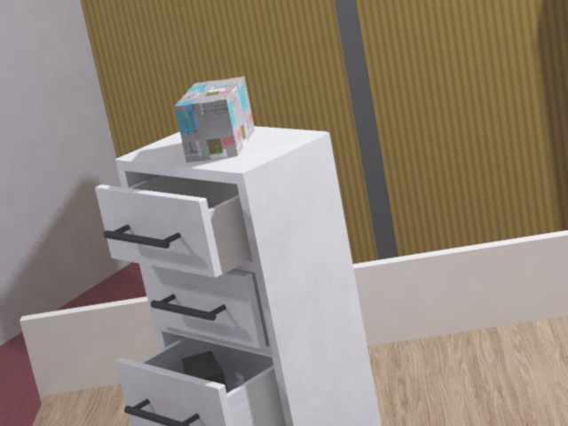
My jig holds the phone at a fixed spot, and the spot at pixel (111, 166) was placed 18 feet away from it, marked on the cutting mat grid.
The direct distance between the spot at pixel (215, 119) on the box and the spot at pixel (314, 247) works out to 0.7 feet.
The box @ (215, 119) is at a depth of 5.9 feet.
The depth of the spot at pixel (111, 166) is 18 feet.
